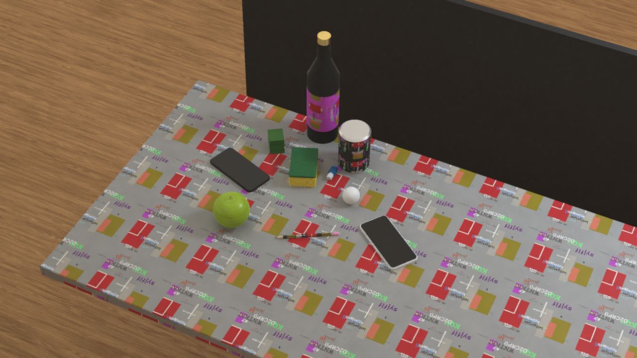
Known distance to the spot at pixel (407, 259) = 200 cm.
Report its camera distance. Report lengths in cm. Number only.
200
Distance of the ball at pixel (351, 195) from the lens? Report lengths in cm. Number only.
208
